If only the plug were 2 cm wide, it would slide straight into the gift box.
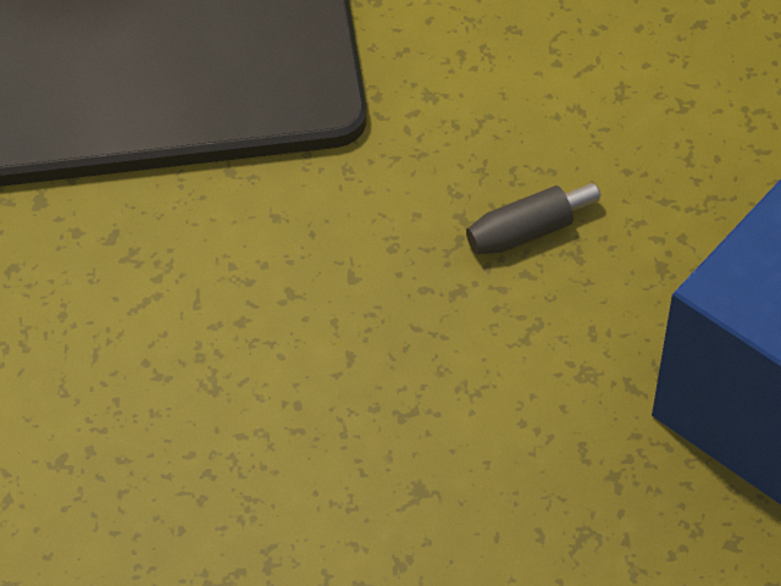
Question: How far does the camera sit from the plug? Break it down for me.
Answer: Real span ≈ 1.2 cm
Edges: (526, 197), (541, 235)
Apparent span = sqrt((541 - 526)^2 + (235 - 197)^2) = 41 px
Focal length ≈ 2160 px
Depth = focal length * real span / apparent span = 2160 * 1.2 / 41 = 63.2 cm
